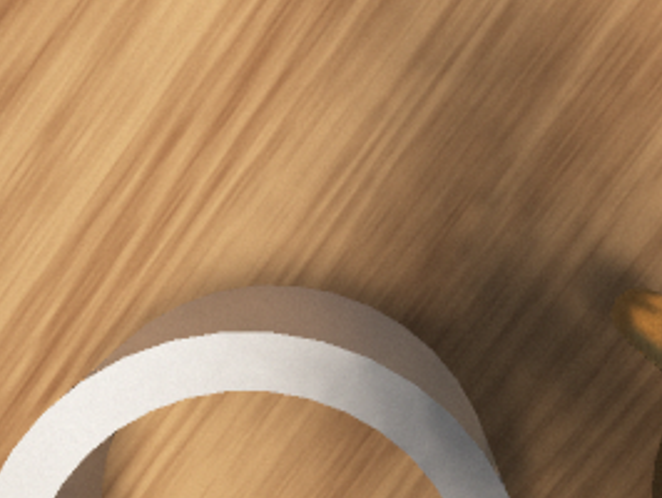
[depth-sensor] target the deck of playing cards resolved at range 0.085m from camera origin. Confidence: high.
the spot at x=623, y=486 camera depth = 0.209m
